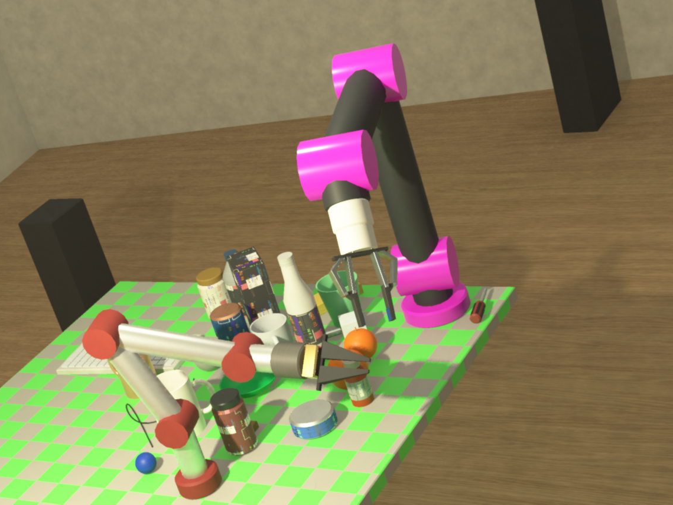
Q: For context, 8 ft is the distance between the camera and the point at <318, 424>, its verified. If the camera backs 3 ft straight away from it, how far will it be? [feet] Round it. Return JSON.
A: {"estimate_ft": 11}
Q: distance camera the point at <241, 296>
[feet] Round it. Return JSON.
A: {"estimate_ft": 9}
